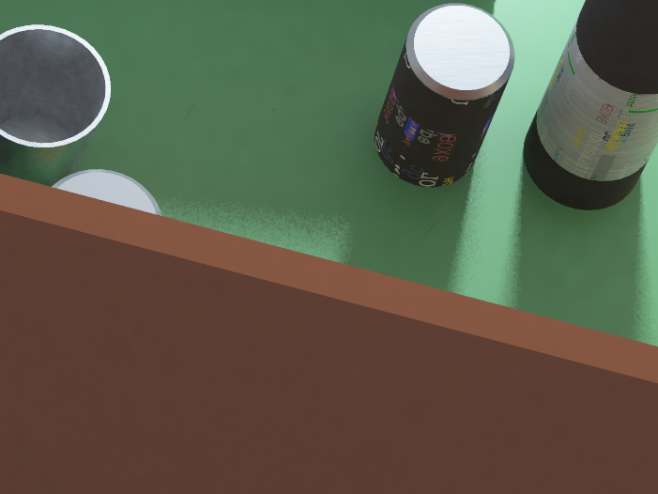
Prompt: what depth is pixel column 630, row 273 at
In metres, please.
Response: around 1.99 m

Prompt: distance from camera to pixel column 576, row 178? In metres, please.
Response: around 1.98 m

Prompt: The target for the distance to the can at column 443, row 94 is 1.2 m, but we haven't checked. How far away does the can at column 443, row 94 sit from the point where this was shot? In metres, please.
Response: around 1.89 m

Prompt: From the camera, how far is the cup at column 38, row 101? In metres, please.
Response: around 1.96 m

